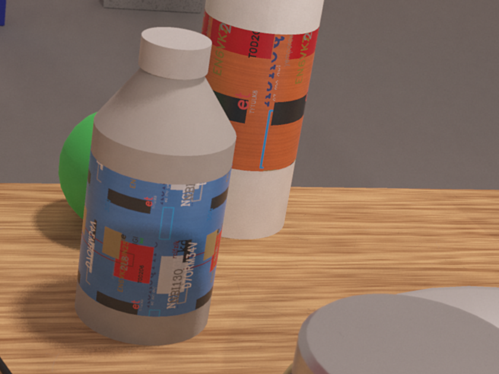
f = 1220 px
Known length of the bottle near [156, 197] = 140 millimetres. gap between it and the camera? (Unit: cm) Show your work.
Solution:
Real size ≈ 14.0 cm (from the question)
Edge pixels: (140, 344), (176, 28)
Size in the image = sqrt((176 - 140)^2 + (344 - 28)^2) = 318 px
Distance = focal length * real size / size in the image = 1220 * 14.0 / 318 = 53.7 cm
